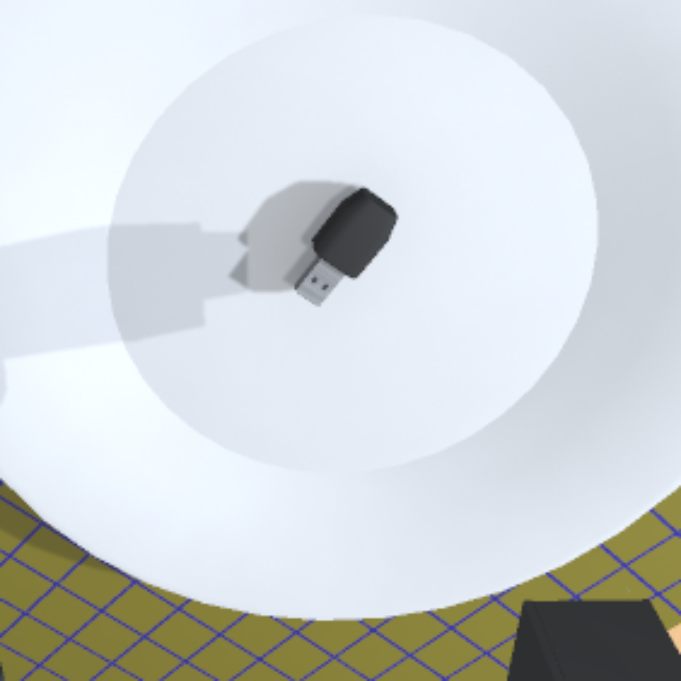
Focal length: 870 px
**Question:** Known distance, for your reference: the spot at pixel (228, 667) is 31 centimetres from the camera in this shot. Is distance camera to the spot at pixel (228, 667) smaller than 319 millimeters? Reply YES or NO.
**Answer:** YES

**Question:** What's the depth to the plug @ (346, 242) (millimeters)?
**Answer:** About 219 millimeters

